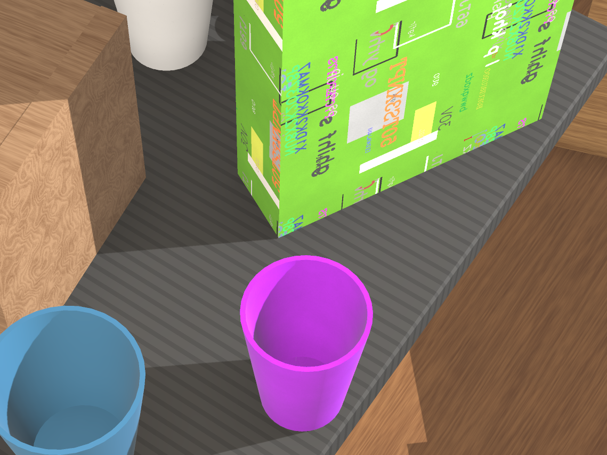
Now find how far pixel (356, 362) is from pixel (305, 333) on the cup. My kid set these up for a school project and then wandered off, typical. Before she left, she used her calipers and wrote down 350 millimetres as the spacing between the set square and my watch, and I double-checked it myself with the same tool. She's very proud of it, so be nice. 73 millimetres
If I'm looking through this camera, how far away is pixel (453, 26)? 847 millimetres
